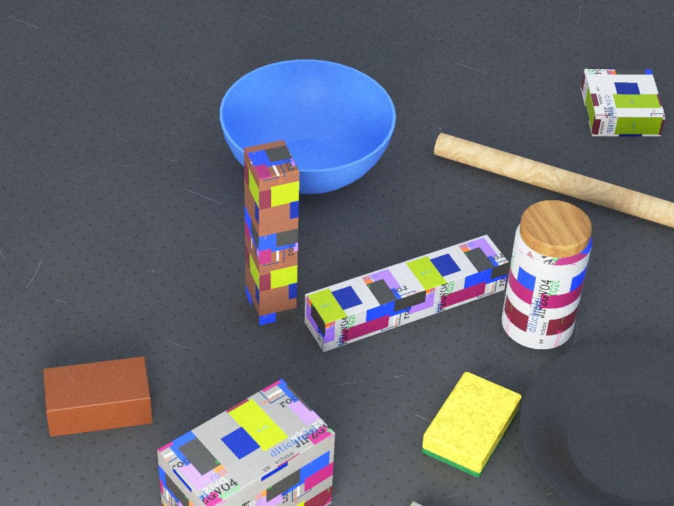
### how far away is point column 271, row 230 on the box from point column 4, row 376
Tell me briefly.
Estimated: 11.2in.

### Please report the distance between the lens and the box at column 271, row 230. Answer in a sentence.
I'd say 52.8in.

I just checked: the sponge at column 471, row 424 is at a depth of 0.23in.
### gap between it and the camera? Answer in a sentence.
About 51.8in, going by the photo. Is 0.23in a typo?

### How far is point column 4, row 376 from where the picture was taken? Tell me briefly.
53.9in from the camera.

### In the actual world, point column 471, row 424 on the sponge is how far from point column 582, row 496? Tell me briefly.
Just about 4.6in.

